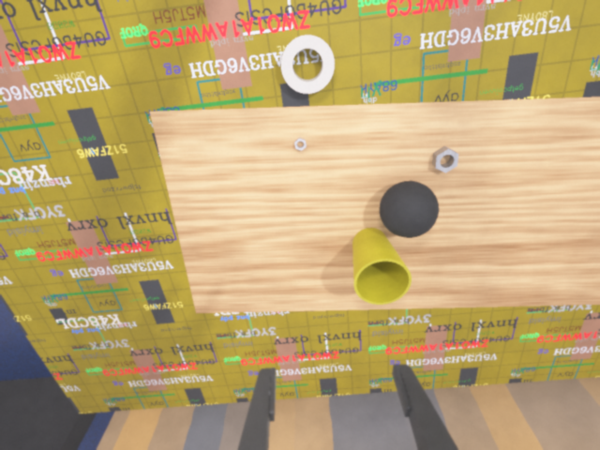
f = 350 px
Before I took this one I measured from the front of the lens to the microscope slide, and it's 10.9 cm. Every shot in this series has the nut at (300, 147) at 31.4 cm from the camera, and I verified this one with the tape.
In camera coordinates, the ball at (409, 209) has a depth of 29.3 cm.
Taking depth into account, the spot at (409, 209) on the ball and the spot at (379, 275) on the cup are 8.2 cm apart.
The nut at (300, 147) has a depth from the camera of 31.4 cm.
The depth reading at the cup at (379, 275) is 34.5 cm.
